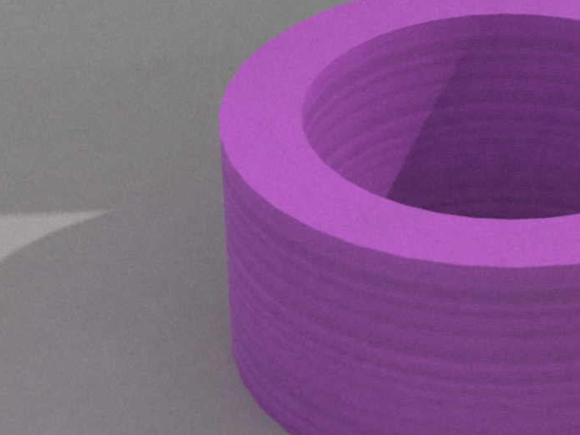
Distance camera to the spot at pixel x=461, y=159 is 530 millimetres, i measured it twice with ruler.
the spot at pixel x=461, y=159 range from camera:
530 millimetres
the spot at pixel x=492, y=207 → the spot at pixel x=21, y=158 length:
105 millimetres
